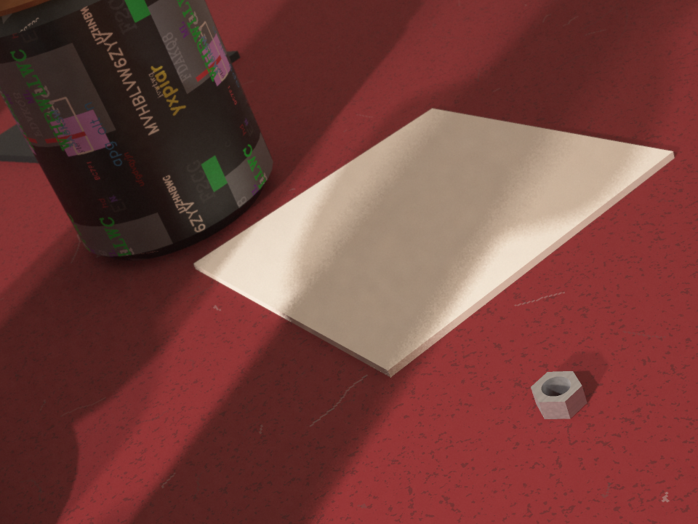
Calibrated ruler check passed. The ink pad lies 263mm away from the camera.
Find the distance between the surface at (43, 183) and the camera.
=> ~458mm.
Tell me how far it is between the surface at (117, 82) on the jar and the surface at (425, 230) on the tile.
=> ~107mm.
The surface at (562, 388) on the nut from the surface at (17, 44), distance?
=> ~197mm.
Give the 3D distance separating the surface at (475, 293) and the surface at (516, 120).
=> ~104mm.
